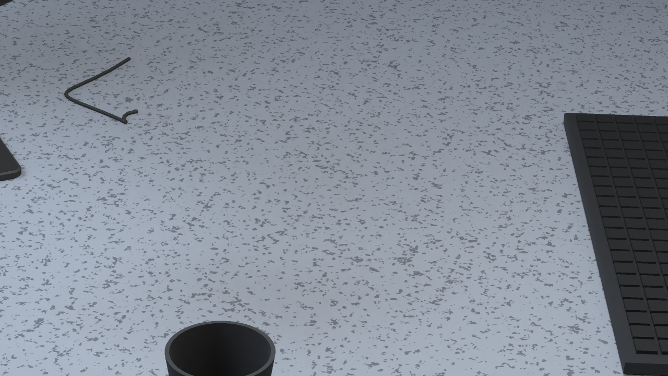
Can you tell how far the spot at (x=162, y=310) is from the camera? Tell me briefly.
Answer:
1292 millimetres or so.
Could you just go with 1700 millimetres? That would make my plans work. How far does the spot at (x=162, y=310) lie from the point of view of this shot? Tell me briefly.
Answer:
The spot at (x=162, y=310) sits about 1292 millimetres away.
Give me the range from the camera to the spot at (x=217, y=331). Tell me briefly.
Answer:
Its depth is about 1140 millimetres.
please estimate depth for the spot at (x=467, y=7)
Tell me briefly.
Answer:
Roughly 1886 millimetres.
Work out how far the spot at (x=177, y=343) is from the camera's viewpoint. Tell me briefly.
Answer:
The camera is 1122 millimetres from the spot at (x=177, y=343).
